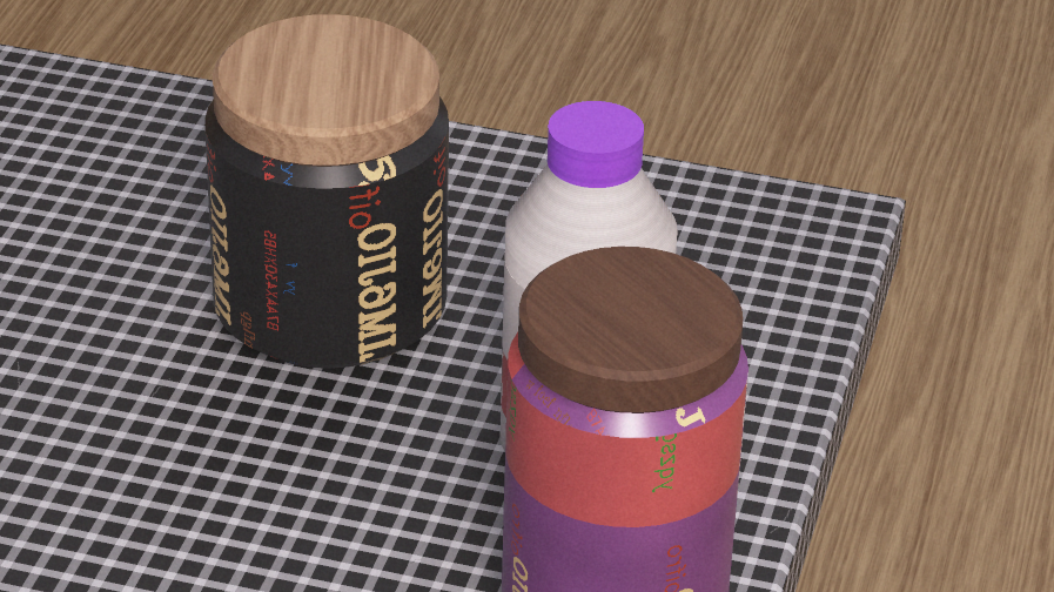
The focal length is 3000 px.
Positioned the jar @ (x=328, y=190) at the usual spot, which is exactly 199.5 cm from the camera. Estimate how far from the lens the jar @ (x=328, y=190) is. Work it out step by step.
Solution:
Depth = 199.5 cm (given)
No estimate is needed, so the answer is 199.5 cm.
